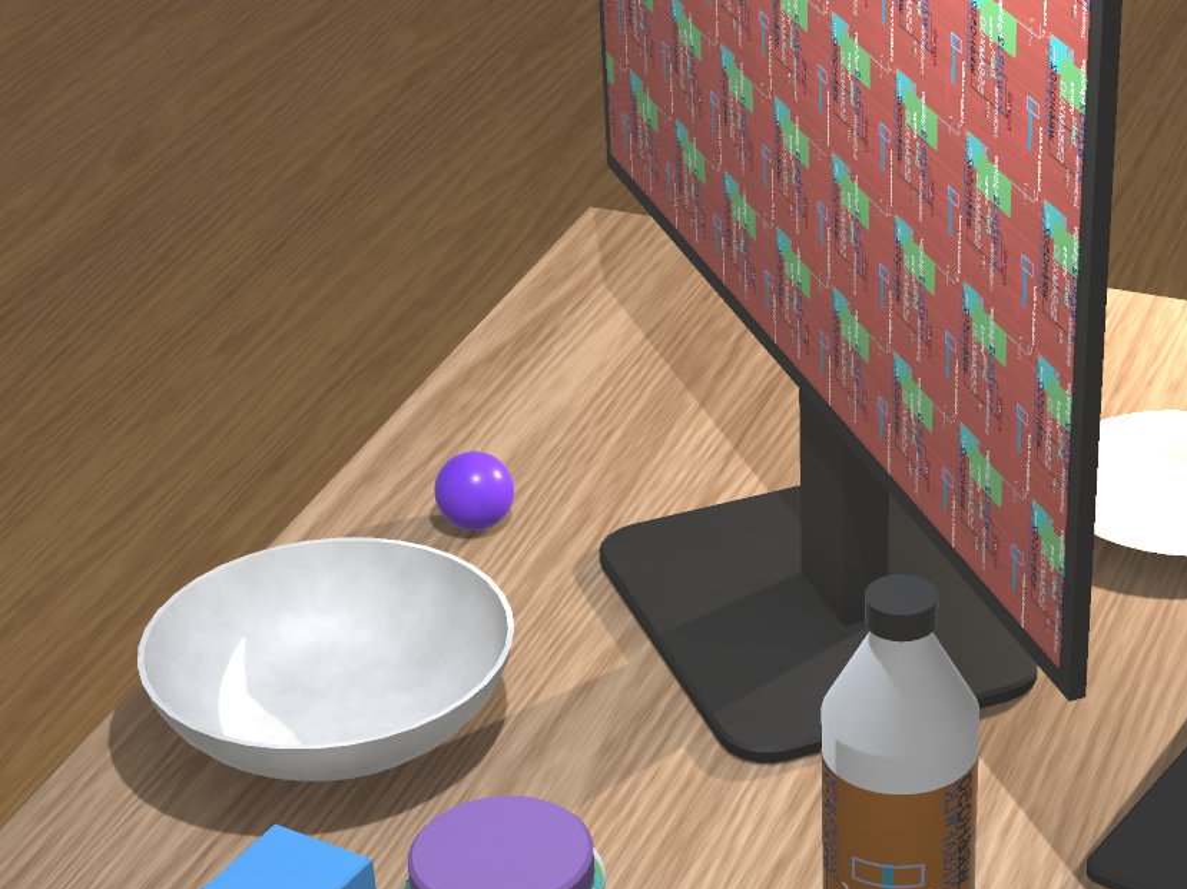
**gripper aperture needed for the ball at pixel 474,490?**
It's about 0.04 m across.

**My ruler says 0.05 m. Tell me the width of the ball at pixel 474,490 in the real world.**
0.05 m

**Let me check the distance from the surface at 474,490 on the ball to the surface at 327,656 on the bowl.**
It comes to 0.16 m.

